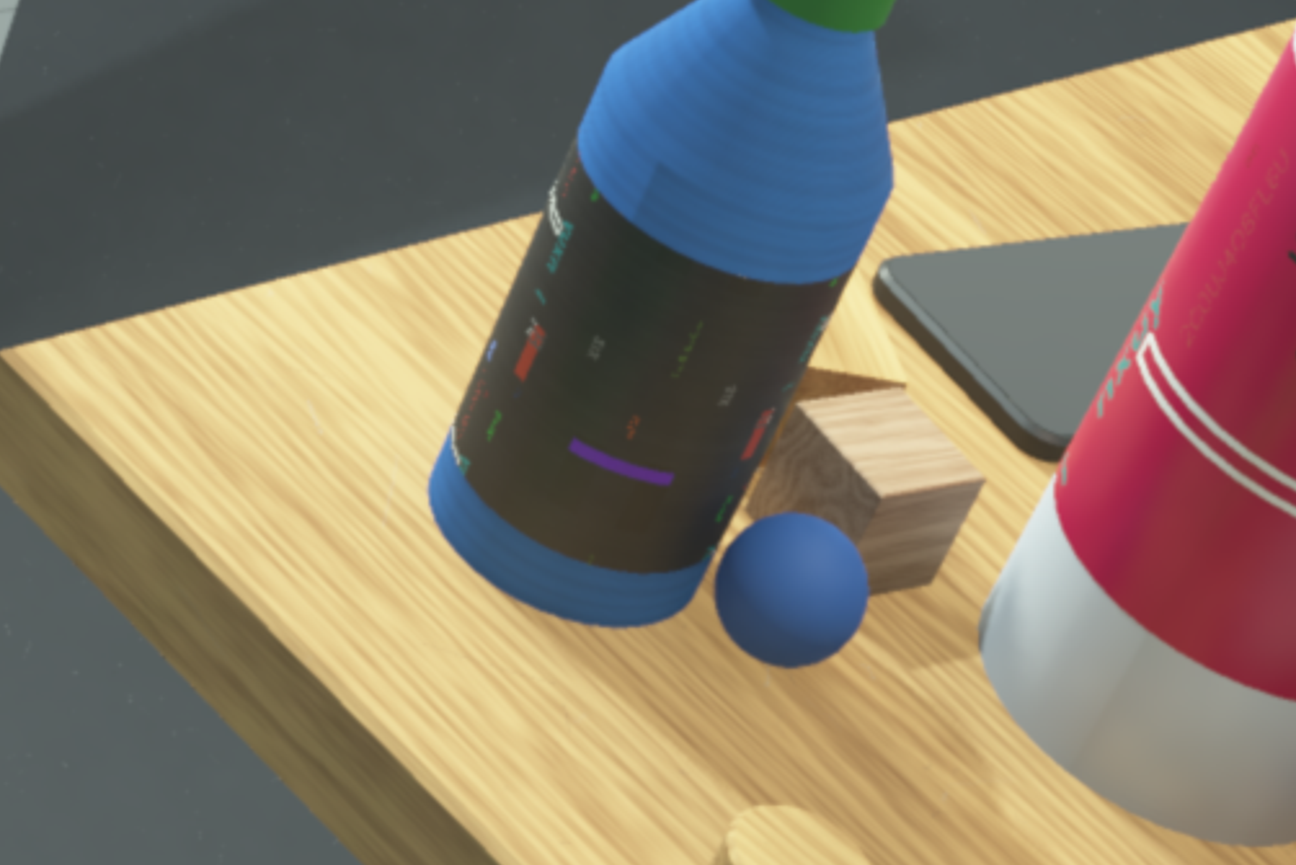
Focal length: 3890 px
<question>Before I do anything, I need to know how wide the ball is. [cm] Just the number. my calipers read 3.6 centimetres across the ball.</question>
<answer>3.6</answer>
